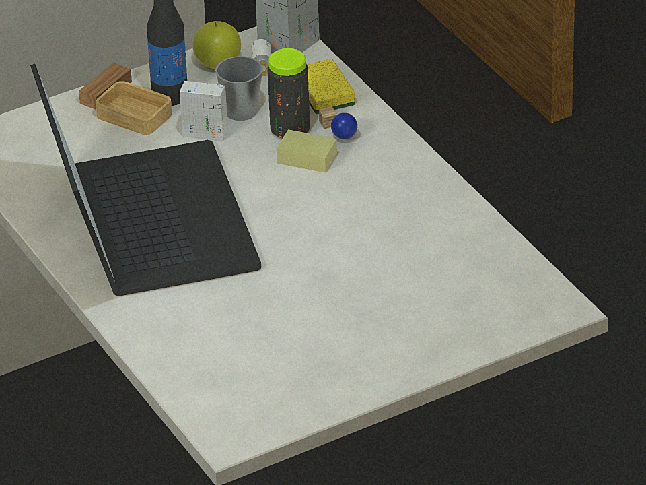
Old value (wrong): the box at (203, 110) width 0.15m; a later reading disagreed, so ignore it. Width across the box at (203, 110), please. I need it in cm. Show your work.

Distance from the camera ≈ 531.0 cm
Opposite edges: (181, 110), (226, 110)
Apparent size = 226 - 181 = 45 px
Focal length ≈ 3320 px
Physical size = distance from the camera * apparent size / focal length = 531.0 * 45 / 3320 = 7.2 cm
